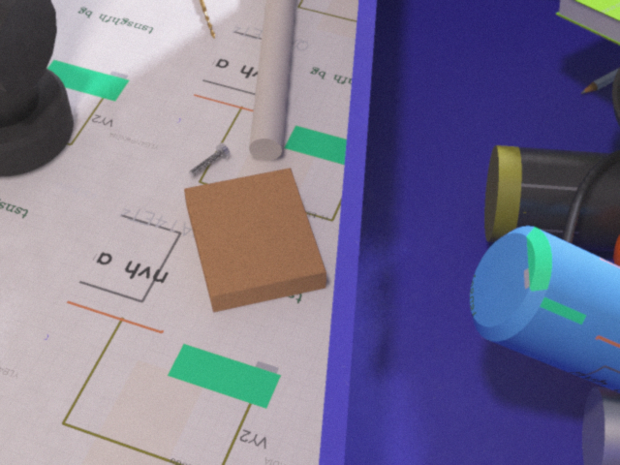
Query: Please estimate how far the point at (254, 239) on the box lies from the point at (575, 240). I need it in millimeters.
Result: 219 mm.
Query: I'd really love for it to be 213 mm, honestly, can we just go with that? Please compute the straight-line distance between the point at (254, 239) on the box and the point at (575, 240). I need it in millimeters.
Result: 219 mm.
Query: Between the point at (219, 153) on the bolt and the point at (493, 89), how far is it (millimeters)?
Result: 229 mm.
